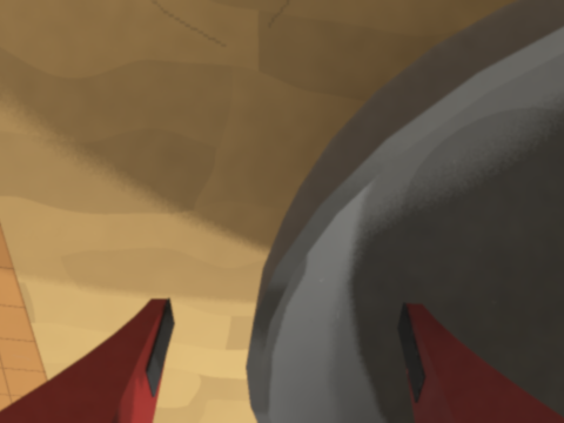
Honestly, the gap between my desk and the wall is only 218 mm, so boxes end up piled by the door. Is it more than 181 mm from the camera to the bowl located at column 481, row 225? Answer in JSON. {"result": false}
